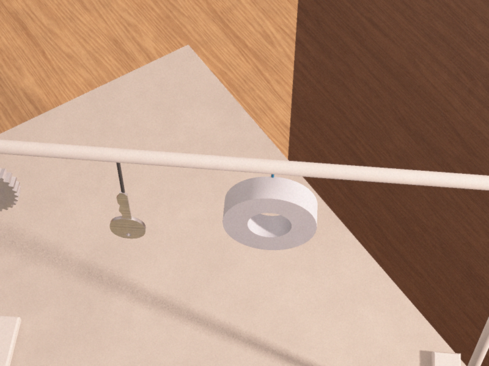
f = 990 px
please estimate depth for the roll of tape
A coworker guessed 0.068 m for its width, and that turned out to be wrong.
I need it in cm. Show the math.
Real span ≈ 6.7 cm
Opposite edges: (223, 213), (316, 213)
Apparent span = 316 - 223 = 93 px
Distance = focal length * real span / apparent span = 990 * 6.7 / 93 = 71.3 cm
